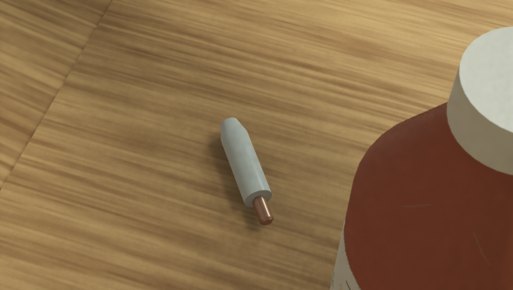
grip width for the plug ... 11 millimetres
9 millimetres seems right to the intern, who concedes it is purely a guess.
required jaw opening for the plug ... 11 millimetres
